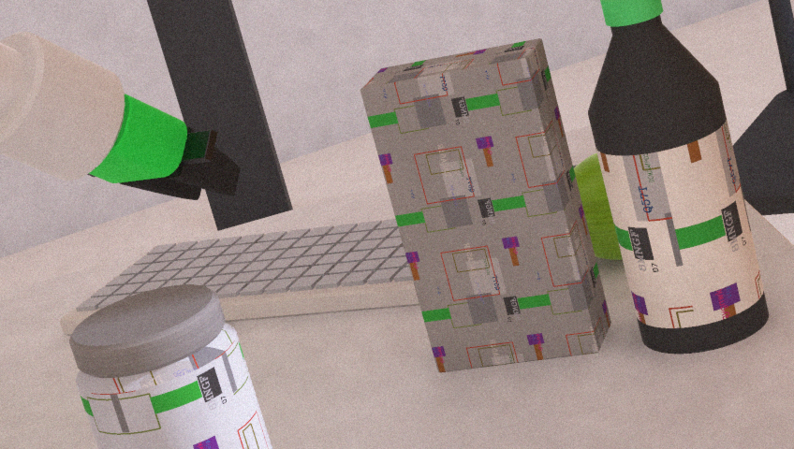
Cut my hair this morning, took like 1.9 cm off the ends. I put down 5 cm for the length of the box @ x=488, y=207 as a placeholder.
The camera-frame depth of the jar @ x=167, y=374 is 78 cm.
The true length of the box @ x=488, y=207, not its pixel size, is 17.2 cm.
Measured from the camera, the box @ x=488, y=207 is 99.7 cm away.
